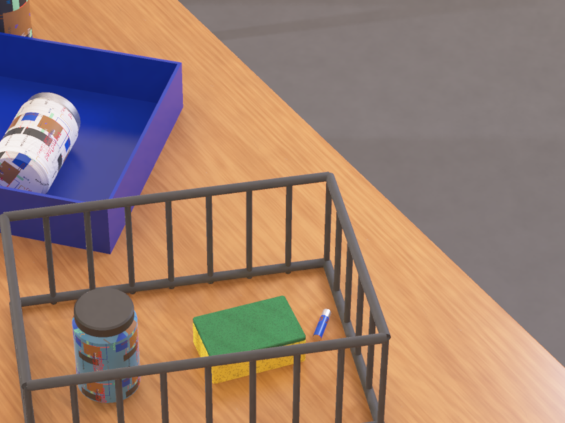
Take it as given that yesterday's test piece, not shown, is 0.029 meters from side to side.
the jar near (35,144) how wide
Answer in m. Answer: 0.08
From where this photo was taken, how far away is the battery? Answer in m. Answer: 2.16
